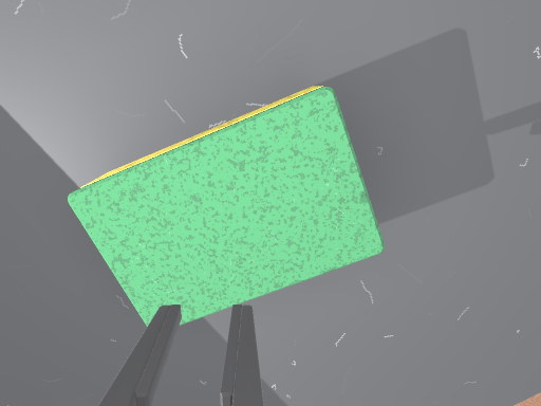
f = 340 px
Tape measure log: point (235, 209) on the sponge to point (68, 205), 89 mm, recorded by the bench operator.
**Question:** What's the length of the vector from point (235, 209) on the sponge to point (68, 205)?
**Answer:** 89 mm.

